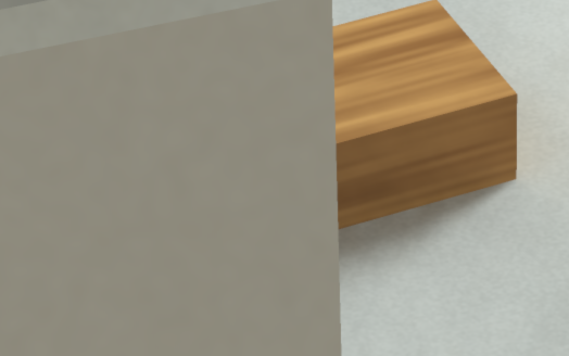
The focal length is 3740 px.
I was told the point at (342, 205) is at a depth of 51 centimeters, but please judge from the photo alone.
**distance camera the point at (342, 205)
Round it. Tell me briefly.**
Maybe 48 centimeters.

